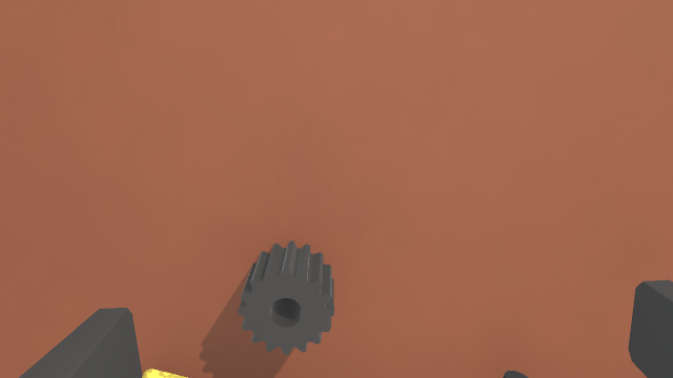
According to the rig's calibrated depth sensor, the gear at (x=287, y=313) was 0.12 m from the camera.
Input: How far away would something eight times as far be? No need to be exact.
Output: 0.96 m
